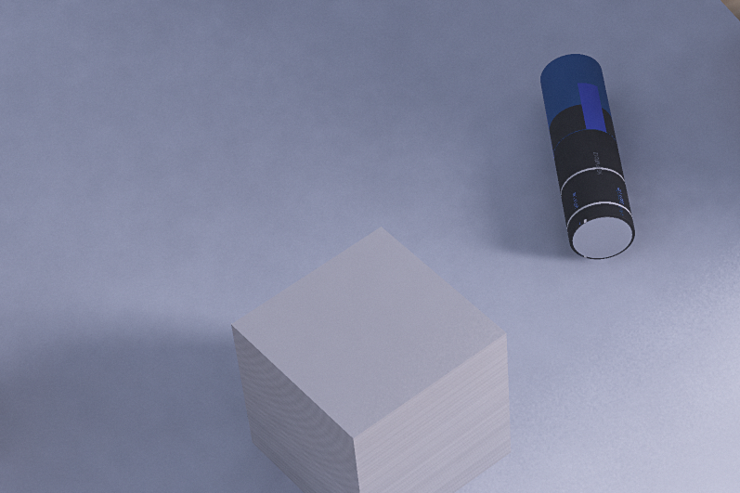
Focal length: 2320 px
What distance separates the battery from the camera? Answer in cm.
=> Approx. 64.6 cm.
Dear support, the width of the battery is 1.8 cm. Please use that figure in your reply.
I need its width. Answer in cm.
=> 1.8 cm.
